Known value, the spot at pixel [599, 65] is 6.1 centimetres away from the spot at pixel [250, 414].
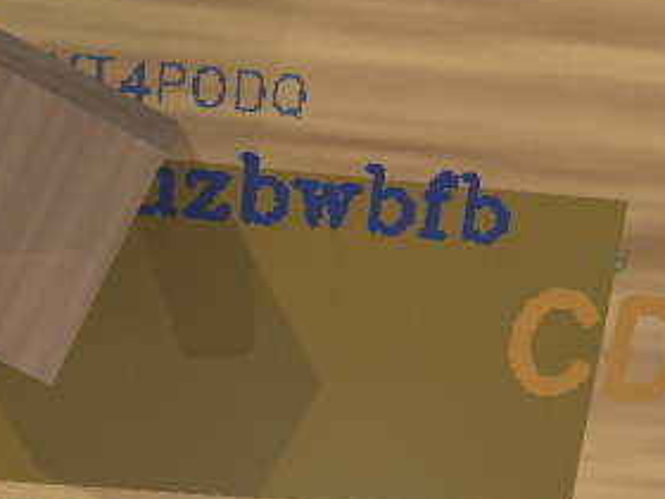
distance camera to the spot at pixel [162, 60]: 12.6 centimetres
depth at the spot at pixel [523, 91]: 13.1 centimetres
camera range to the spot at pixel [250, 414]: 13.7 centimetres
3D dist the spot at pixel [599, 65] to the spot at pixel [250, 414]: 6.1 centimetres
